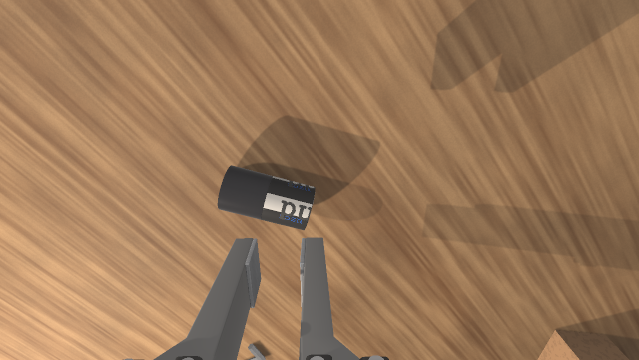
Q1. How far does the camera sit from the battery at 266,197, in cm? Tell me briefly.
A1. Looks like 16 centimeters.

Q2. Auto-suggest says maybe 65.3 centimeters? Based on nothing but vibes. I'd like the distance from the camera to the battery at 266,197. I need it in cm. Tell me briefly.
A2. Roughly 16 centimeters.

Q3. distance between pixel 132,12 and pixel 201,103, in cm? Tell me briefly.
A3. 5.2 centimeters or so.

